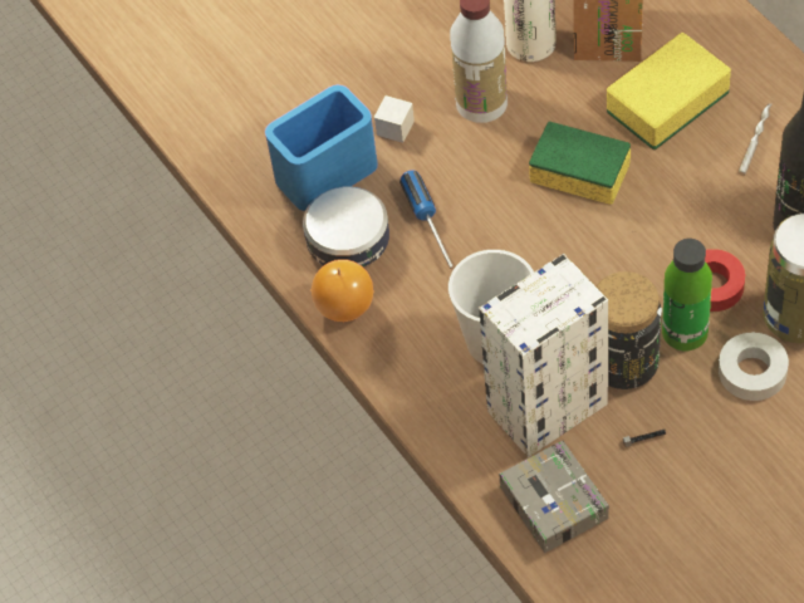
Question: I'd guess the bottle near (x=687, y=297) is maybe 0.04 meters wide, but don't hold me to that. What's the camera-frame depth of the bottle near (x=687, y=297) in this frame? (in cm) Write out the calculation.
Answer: True size ≈ 4.3 cm
Edge pixels: (663, 293), (710, 295)
Size in pixels = √((710 − 663)² + (295 − 293)²) = 47 px
Focal length ≈ 2230 px
Distance = focal length × true size ÷ size in pixels = 2230 × 4.3 ÷ 47 = 204.0 cm
